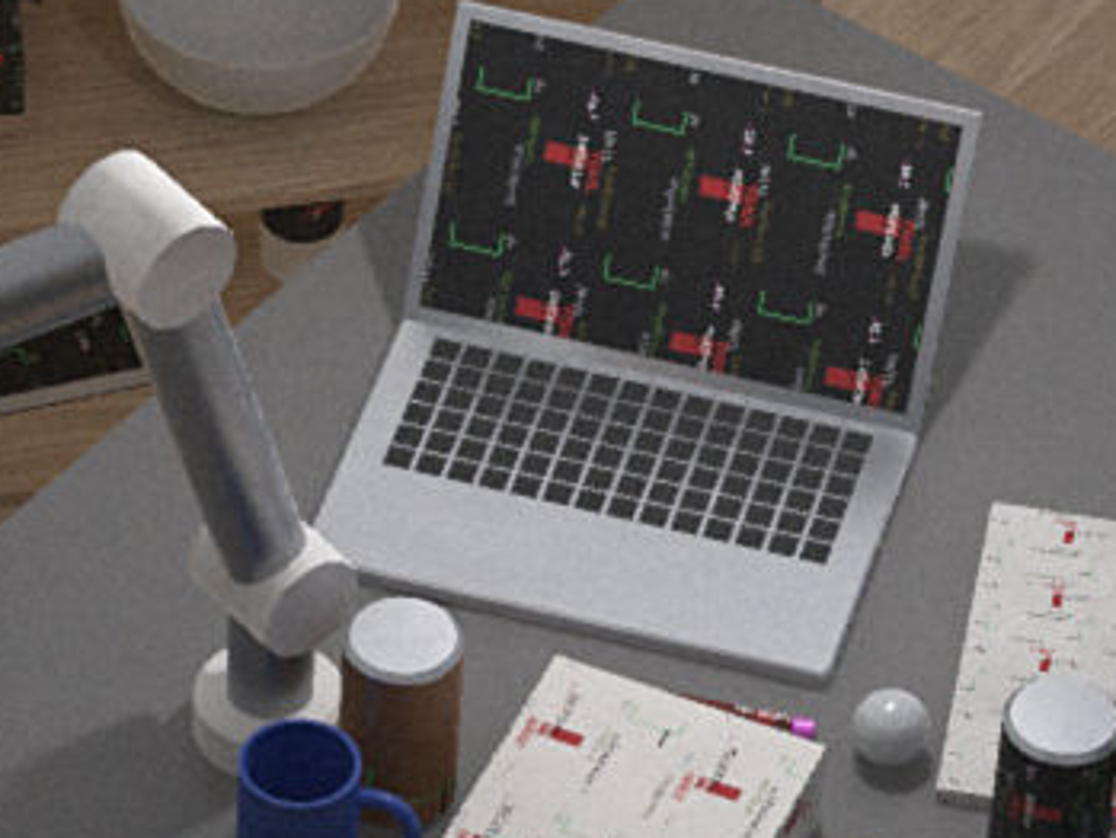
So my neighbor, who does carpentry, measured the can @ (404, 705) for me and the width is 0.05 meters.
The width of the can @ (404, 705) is 0.05 meters.
